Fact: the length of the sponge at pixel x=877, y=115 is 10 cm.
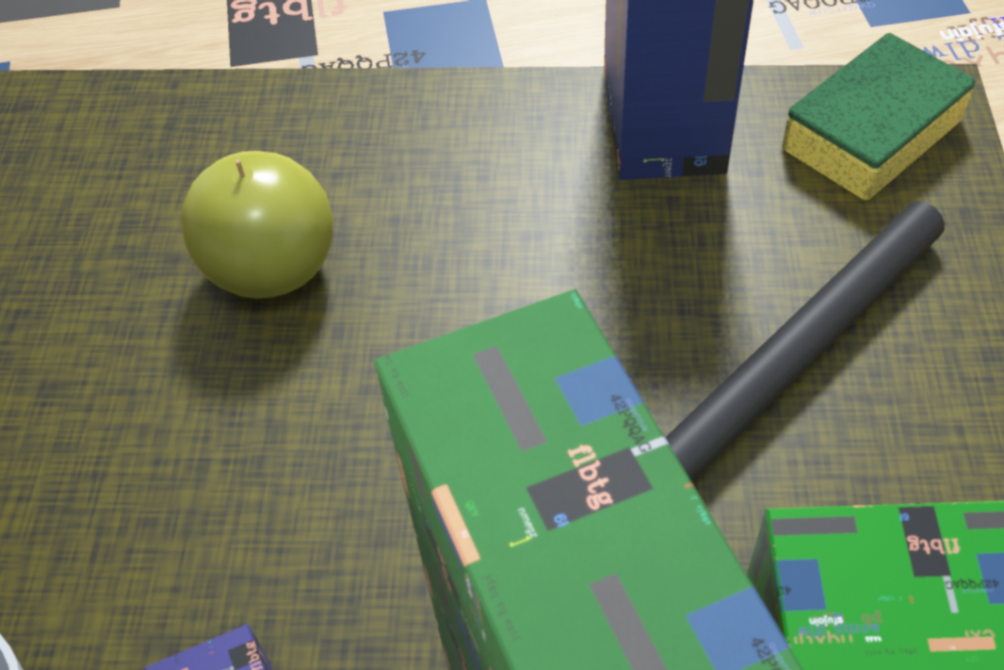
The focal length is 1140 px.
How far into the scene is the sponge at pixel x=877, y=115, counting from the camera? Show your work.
Real span ≈ 10.0 cm, as given
Endpoints: (813, 167), (939, 59)
Span in the image = sqrt((939 - 813)^2 + (167 - 59)^2) = 166 px
Distance from the camera = focal length * real span / span in the image = 1140 * 10.0 / 166 = 68.7 cm
